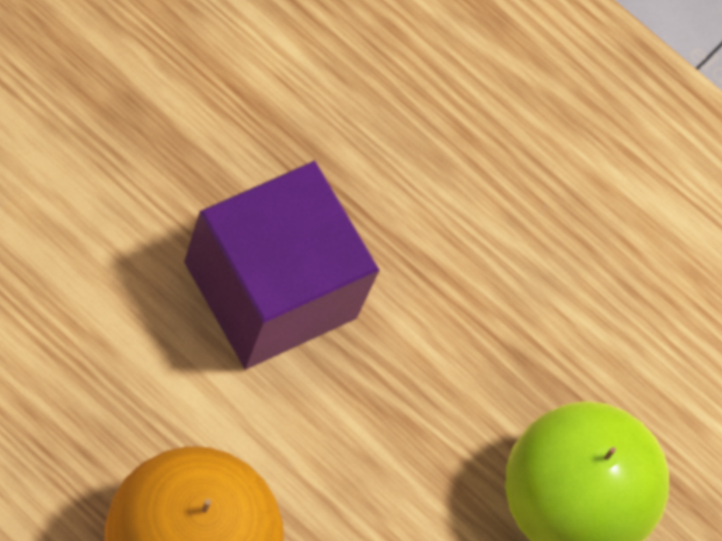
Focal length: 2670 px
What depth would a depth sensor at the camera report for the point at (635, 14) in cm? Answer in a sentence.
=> The camera is 234.9 cm from the point at (635, 14).
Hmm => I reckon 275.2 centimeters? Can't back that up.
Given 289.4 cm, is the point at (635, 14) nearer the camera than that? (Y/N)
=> Y
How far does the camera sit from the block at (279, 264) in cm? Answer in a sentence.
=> It's roughly 113.9 cm from the lens.
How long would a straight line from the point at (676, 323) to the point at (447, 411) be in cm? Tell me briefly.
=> Looks like 11.7 cm.
